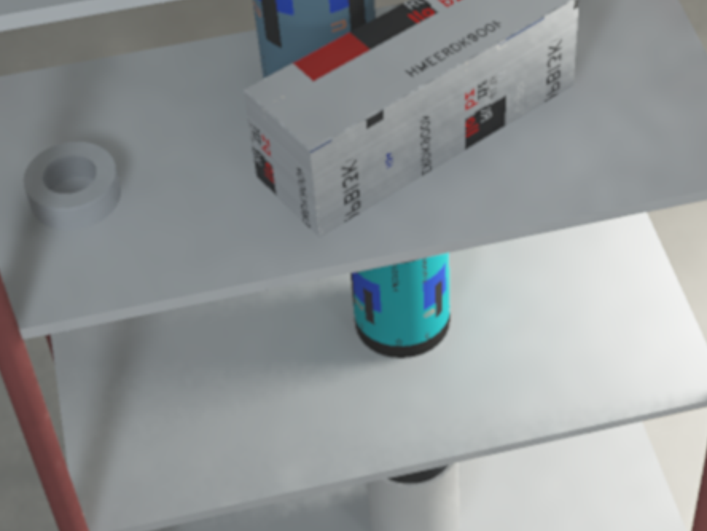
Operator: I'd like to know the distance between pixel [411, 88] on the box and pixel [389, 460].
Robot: It comes to 29.9 centimetres.
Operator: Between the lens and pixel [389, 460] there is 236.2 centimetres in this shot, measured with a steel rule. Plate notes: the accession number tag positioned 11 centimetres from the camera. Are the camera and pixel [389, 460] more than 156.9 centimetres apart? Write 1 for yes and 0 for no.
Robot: 1
